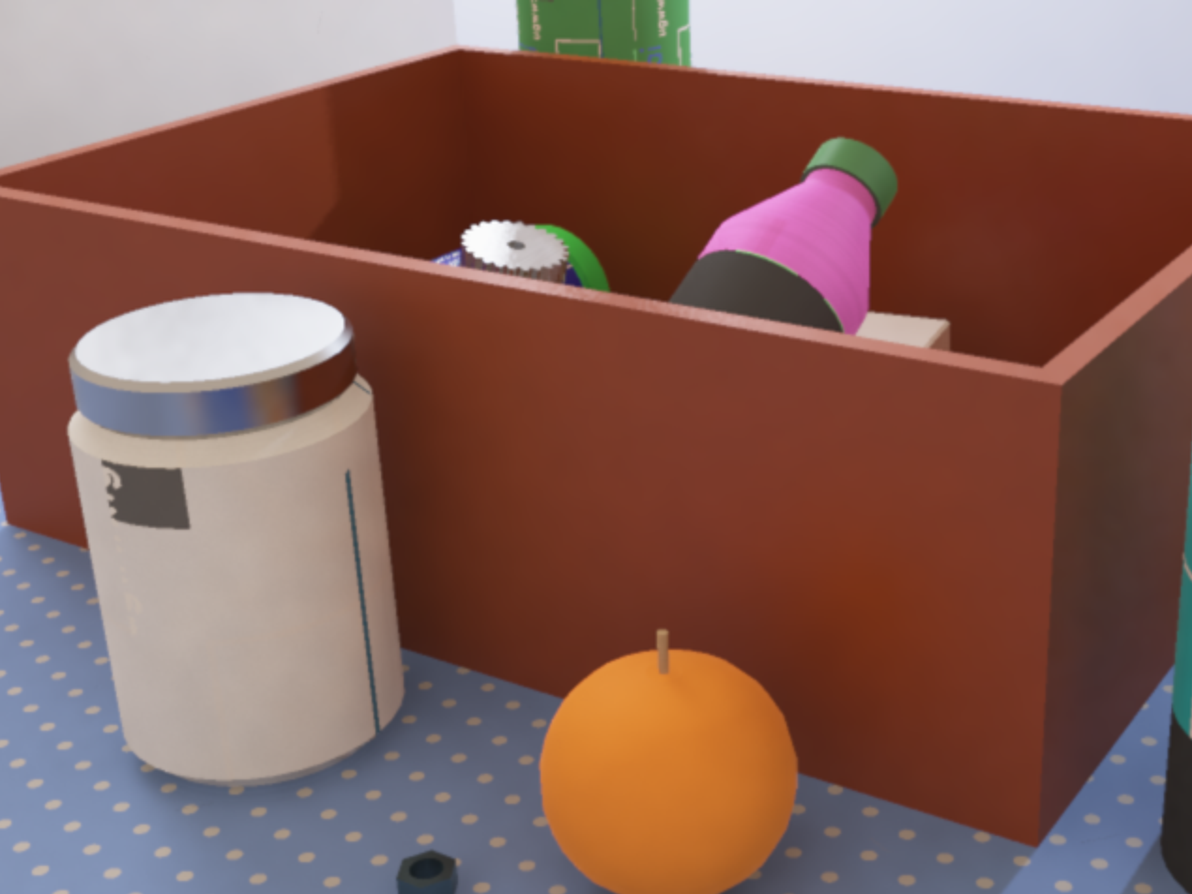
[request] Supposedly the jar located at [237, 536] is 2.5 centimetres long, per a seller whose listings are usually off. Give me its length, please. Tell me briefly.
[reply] 12.8 centimetres end to end.
